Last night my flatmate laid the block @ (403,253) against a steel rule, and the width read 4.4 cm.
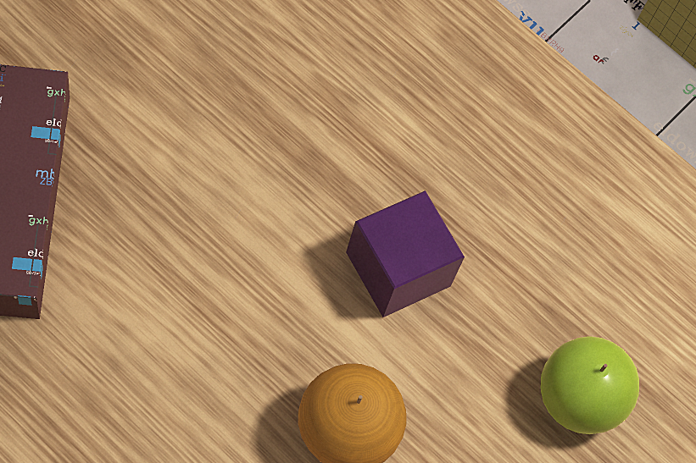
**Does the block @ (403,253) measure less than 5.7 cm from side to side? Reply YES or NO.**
YES

